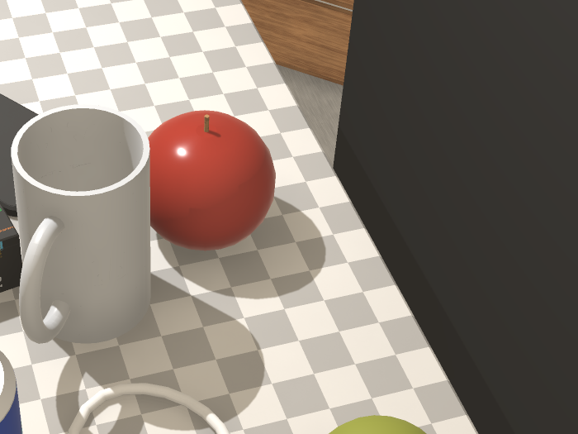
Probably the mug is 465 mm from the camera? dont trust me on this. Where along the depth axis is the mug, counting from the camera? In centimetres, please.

roughly 60.3 cm

